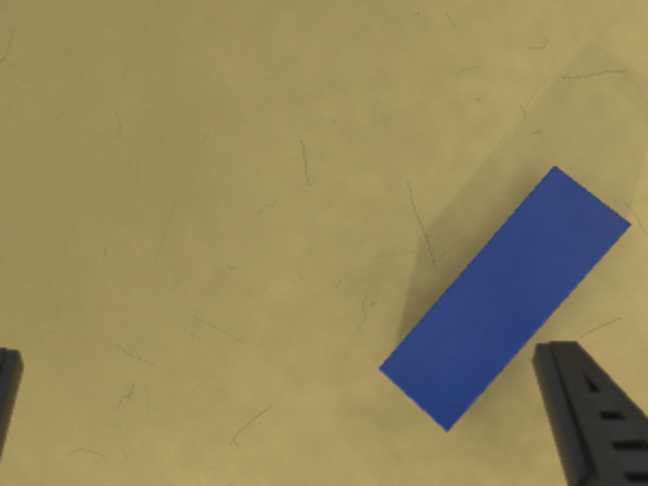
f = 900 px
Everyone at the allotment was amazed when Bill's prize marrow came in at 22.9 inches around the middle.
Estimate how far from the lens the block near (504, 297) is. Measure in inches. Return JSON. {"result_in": 7.8}
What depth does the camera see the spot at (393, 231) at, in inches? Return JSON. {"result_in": 8.8}
